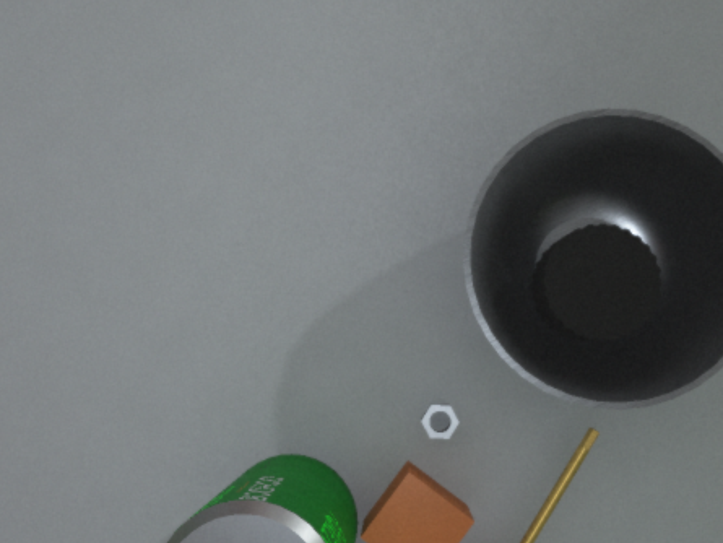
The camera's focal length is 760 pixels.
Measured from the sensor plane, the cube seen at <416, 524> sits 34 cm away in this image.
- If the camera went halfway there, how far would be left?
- It works out to 17 cm.
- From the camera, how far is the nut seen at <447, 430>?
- 37 cm.
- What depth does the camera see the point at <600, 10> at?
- 40 cm from the camera.
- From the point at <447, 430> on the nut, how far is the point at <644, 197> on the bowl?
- It comes to 15 cm.
